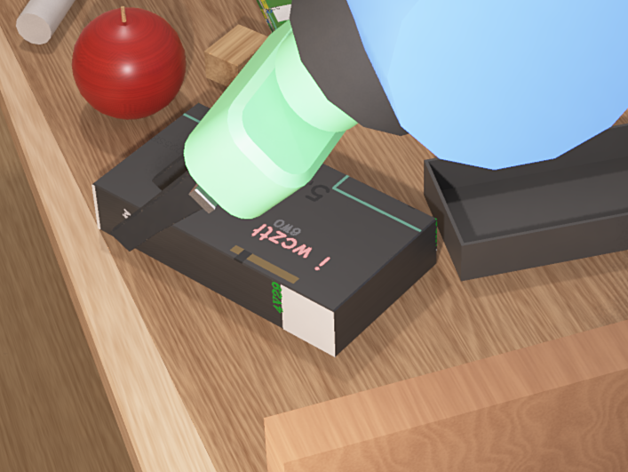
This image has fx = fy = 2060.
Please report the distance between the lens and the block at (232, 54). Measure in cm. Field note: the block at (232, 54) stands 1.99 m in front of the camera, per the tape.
199
